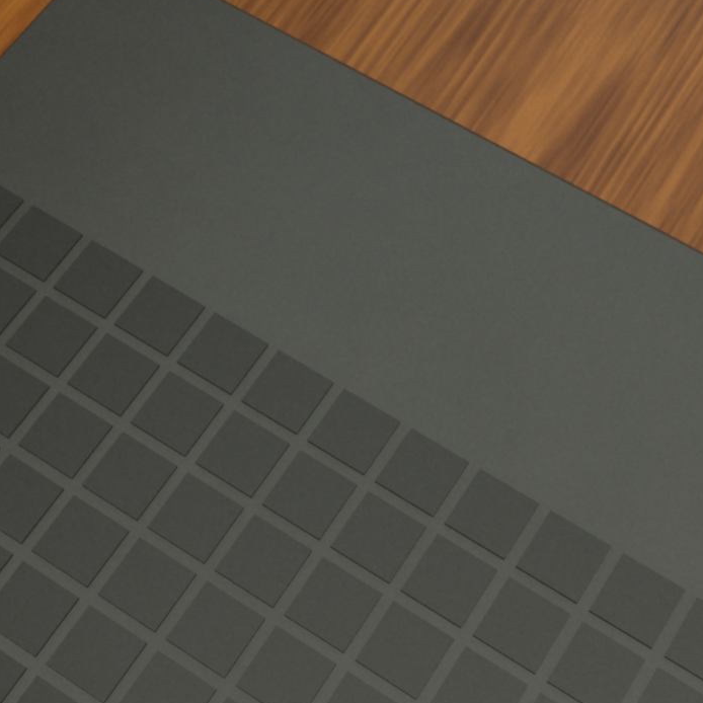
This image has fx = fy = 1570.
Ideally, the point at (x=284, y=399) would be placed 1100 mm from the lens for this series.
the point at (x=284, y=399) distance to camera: 377 mm.
